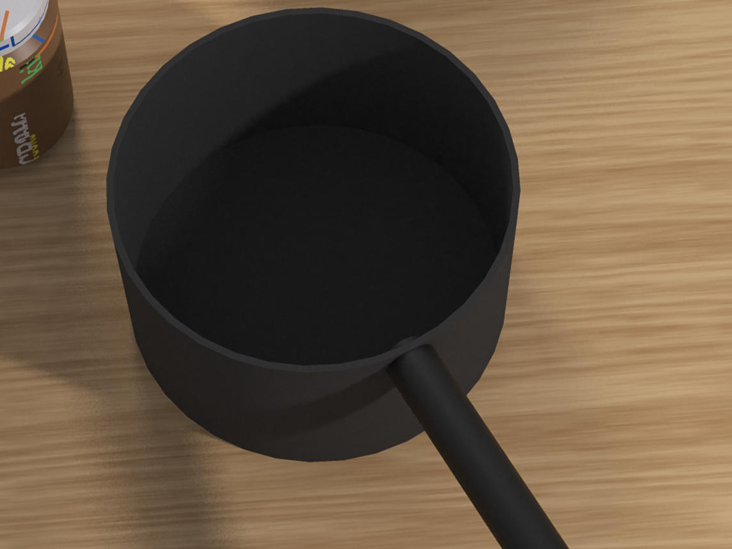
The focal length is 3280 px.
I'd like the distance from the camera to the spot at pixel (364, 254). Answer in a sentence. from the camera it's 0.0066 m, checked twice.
That 0.0066 m doesn't fit this picture. I'd estimate 1.43 m.
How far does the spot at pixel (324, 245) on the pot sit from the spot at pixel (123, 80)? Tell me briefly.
Around 0.13 m, point to point.
